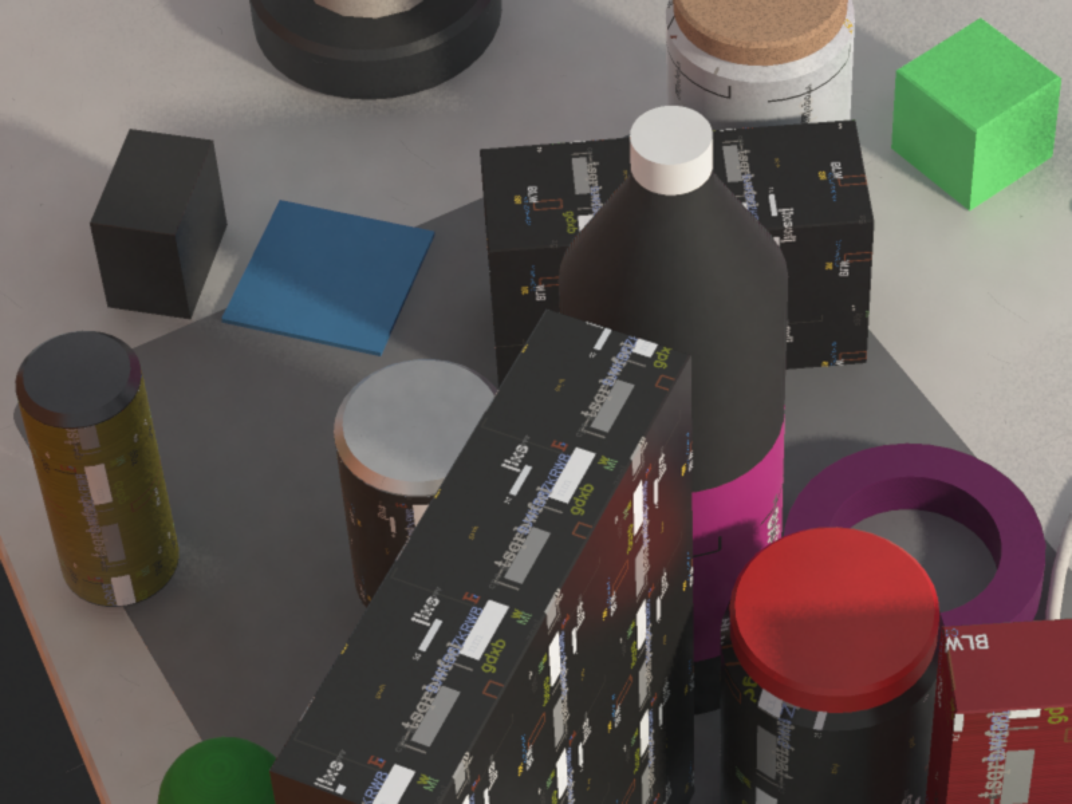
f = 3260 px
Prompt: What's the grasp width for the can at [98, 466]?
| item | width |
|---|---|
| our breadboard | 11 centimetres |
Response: 5 centimetres

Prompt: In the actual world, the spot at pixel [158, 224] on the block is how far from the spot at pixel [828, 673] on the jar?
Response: 44 centimetres

